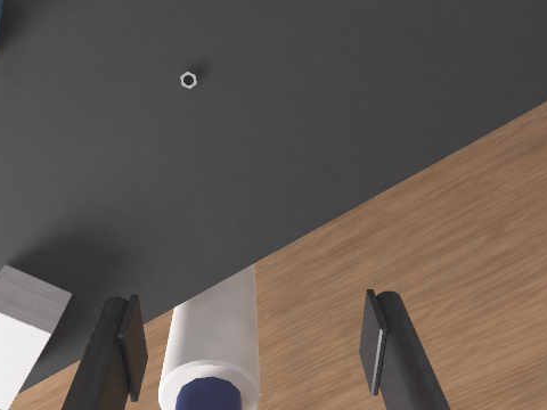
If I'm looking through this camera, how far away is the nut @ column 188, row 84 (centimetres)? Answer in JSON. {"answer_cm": 30.9}
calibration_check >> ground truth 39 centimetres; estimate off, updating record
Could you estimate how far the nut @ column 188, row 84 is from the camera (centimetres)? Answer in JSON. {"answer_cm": 39}
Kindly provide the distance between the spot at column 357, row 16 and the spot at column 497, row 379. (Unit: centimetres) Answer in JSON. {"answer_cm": 44.1}
